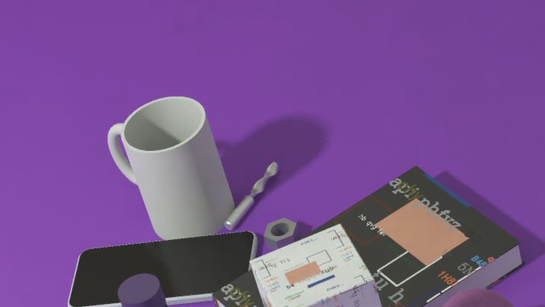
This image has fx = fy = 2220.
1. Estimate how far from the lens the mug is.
Around 1.85m
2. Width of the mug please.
Around 0.08m
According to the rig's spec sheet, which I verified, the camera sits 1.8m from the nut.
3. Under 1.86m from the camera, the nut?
Yes
